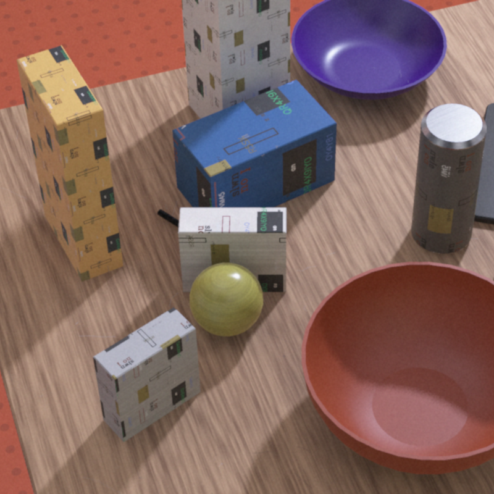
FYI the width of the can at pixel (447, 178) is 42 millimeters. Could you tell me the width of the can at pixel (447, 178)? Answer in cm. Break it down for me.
True size = 4.2 cm (as stated)
So the width is 4.2 cm.
